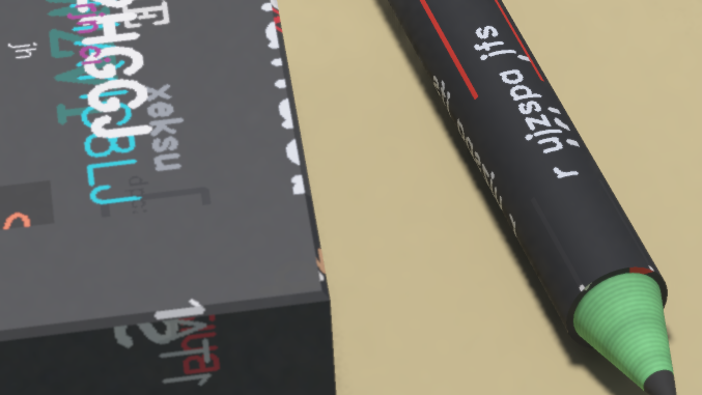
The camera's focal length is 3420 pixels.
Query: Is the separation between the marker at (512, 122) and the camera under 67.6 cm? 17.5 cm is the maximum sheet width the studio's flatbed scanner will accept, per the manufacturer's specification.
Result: Yes.
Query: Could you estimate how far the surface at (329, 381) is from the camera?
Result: 37.1 cm.
